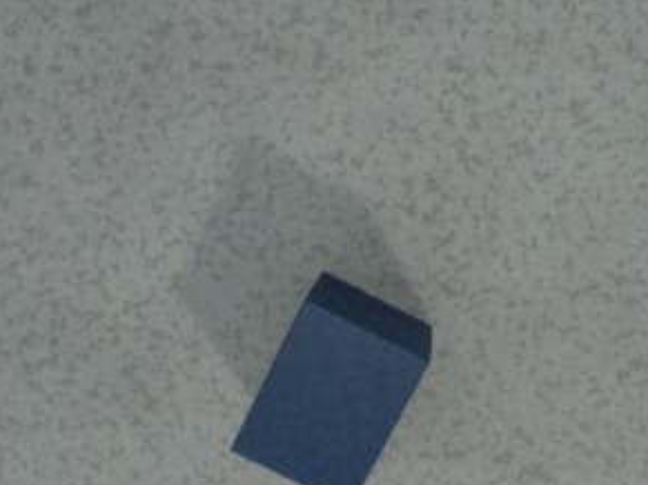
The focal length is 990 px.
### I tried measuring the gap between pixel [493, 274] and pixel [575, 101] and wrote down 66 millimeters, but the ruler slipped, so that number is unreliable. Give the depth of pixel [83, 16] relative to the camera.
Maybe 266 millimeters.

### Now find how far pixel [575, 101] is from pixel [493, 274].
Straight line: 49 millimeters.

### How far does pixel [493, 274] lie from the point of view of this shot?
Its depth is about 263 millimeters.

